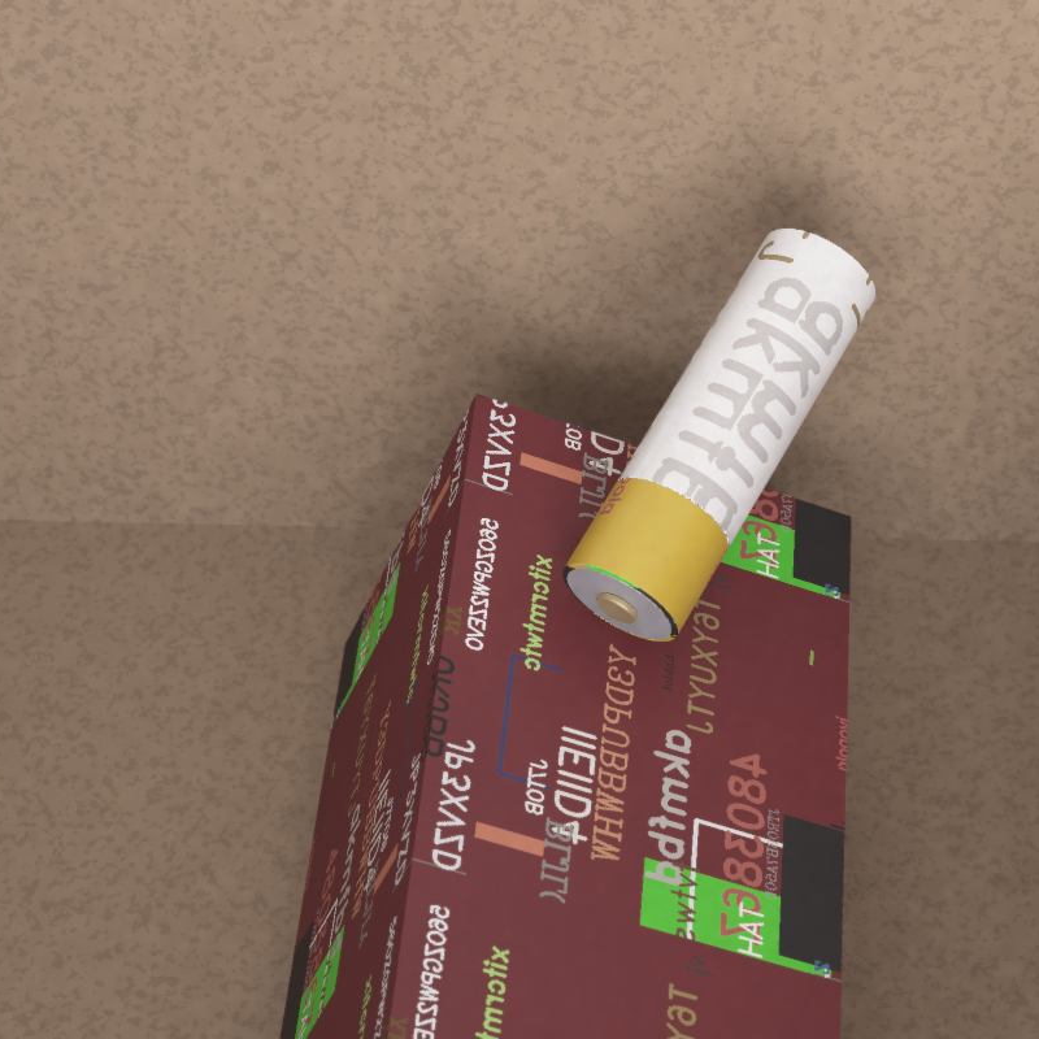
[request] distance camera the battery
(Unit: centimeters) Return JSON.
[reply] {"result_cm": 51}
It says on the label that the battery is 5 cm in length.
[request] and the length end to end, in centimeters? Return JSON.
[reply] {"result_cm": 5}
